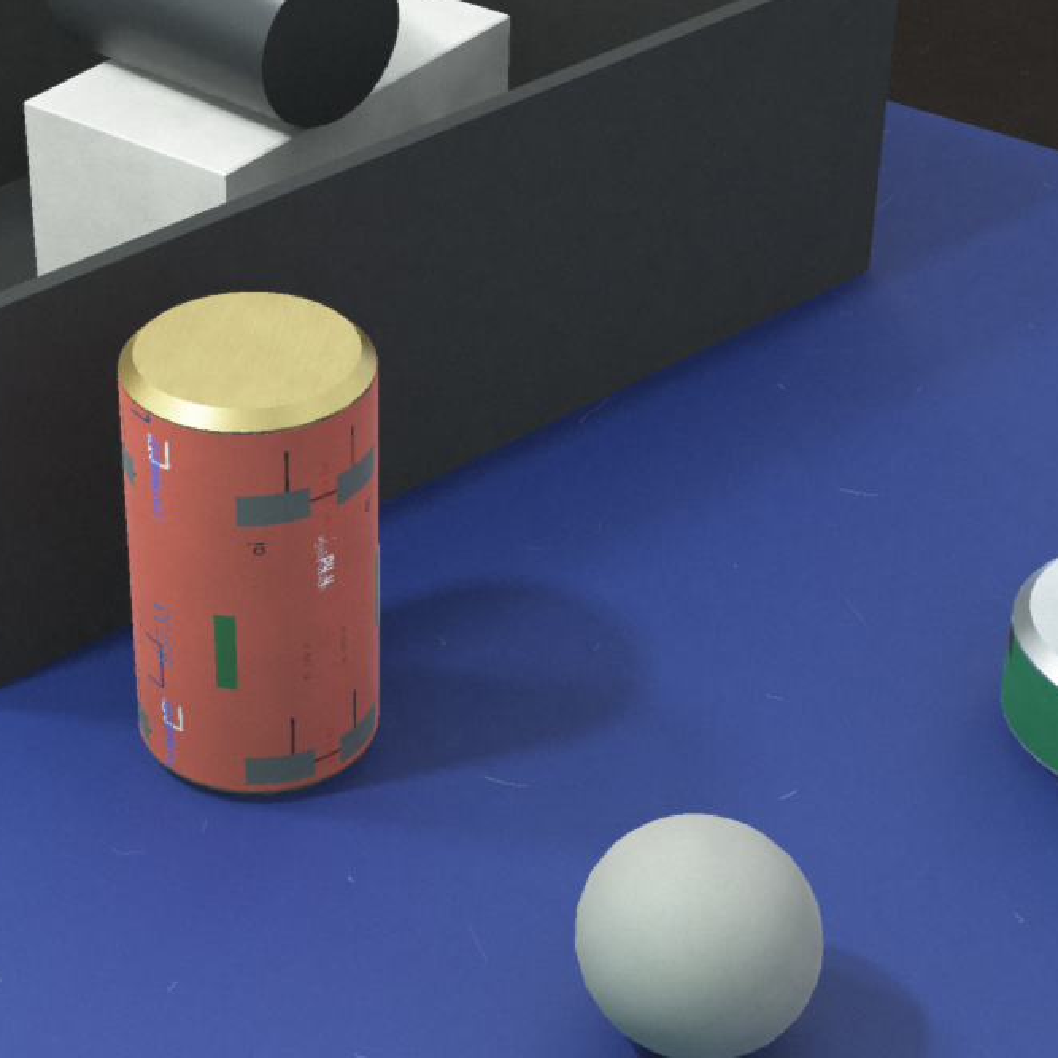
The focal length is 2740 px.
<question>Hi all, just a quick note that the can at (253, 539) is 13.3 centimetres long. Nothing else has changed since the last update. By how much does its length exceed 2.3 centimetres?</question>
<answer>11 centimetres</answer>
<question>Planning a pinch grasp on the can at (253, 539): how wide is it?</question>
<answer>about 6.4 centimetres</answer>
